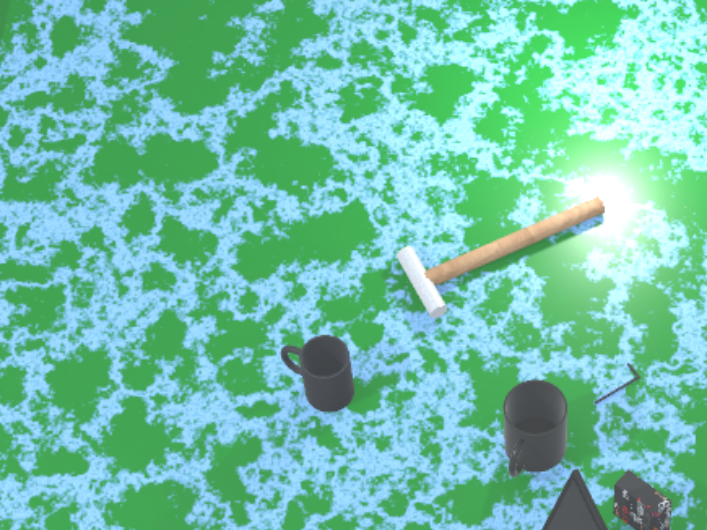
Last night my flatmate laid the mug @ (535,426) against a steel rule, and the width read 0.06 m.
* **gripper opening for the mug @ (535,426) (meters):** 0.06
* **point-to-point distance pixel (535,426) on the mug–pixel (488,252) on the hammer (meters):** 0.2
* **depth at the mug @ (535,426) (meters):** 2.38
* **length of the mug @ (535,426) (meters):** 0.09
